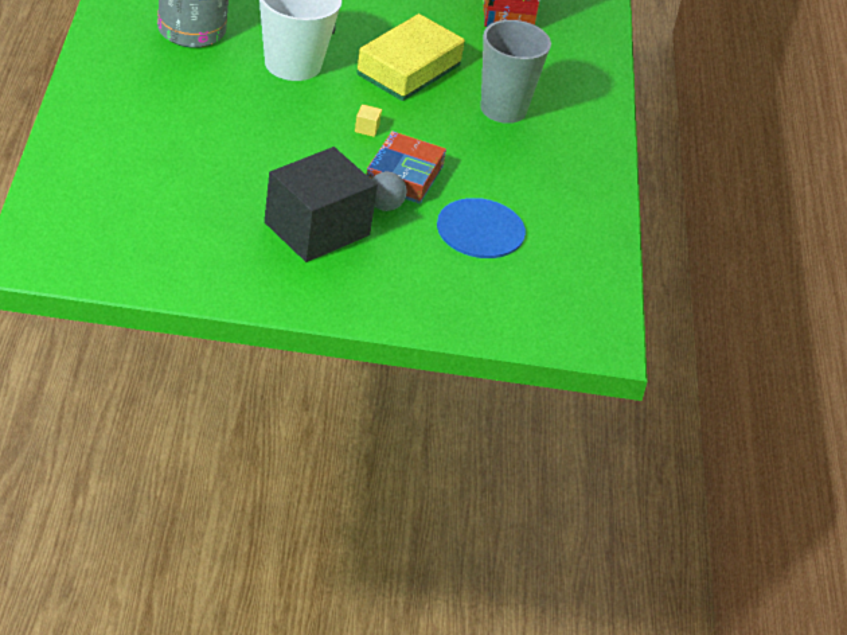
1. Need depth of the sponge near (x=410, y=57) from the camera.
2.11 meters.
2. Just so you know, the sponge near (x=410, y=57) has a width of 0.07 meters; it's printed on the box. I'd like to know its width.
0.07 meters.
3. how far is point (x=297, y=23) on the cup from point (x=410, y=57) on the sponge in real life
0.13 meters.
